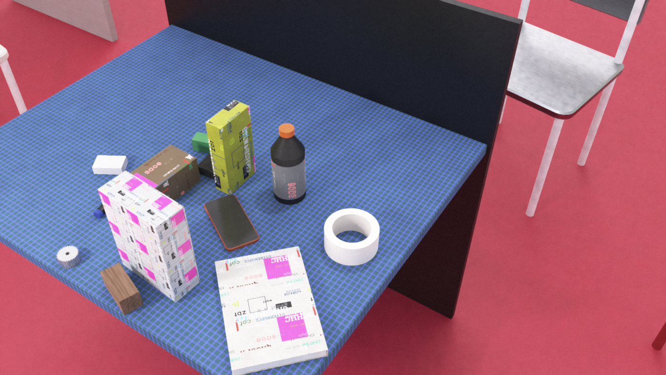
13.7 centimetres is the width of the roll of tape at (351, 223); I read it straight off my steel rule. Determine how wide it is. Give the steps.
Actual span: about 13.7 cm, as given
There's nothing to calculate: the width is 13.7 cm.
